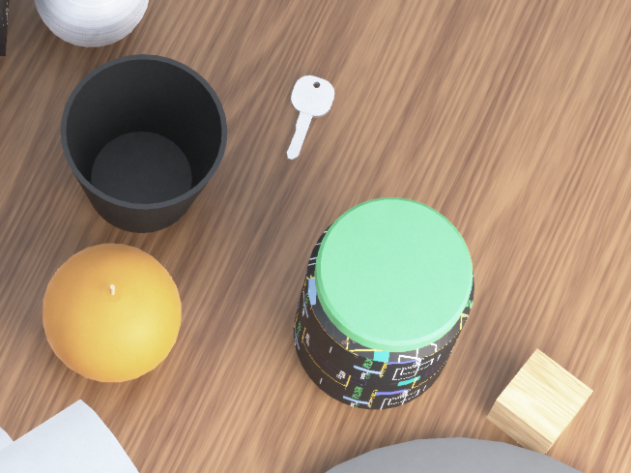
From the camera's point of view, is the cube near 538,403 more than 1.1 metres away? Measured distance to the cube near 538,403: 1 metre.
No
